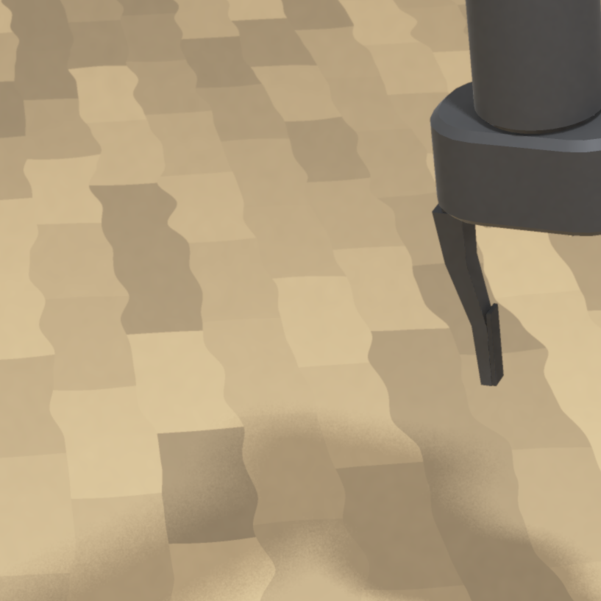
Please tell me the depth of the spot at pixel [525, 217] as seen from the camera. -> 117.9 cm
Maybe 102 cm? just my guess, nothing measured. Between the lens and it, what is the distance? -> 117.9 cm
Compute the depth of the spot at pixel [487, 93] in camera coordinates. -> 116.4 cm
